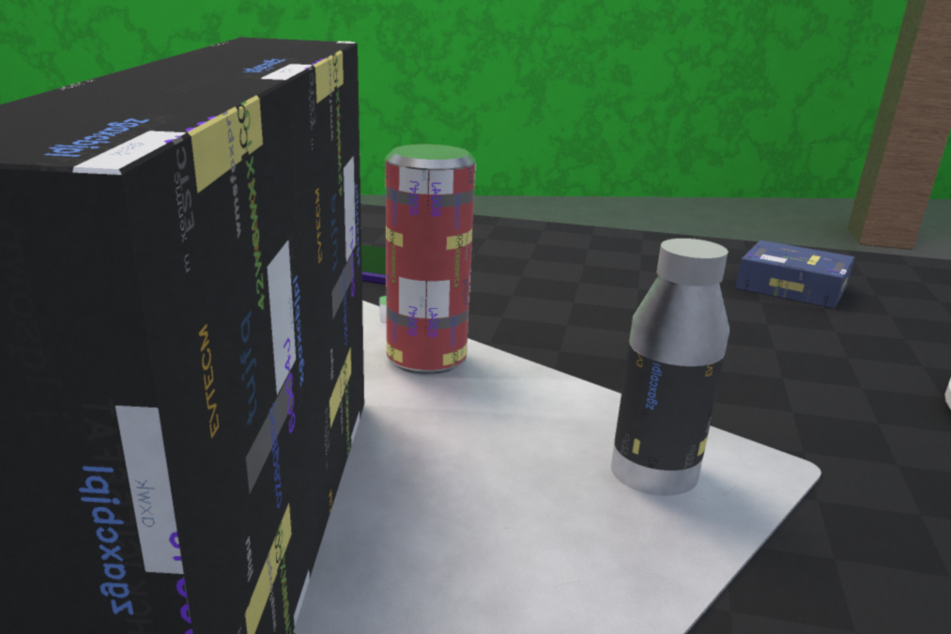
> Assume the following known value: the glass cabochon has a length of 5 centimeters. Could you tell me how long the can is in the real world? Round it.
14 centimeters
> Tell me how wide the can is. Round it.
5 centimeters
